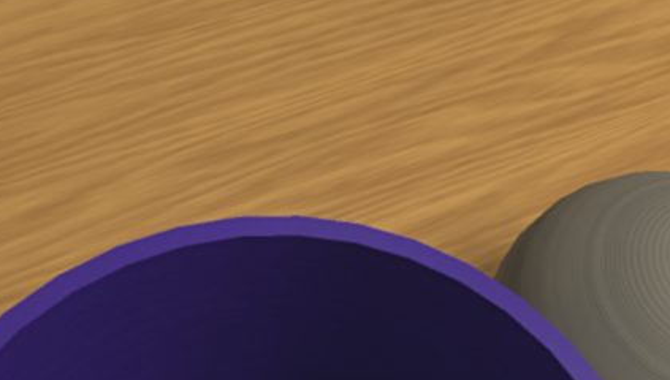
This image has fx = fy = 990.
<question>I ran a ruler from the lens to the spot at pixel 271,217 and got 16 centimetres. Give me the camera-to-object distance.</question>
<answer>16 centimetres</answer>
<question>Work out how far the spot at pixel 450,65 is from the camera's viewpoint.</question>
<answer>32.1 centimetres</answer>
